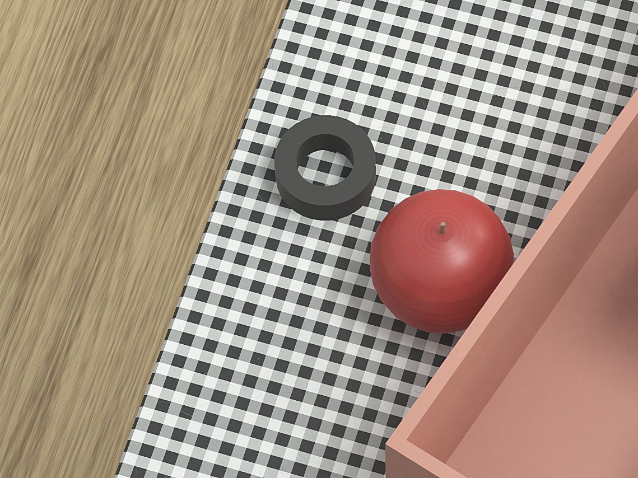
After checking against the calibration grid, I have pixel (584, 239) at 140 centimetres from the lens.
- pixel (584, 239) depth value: 140 centimetres.
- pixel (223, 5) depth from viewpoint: 220 centimetres.
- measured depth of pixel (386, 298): 139 centimetres.
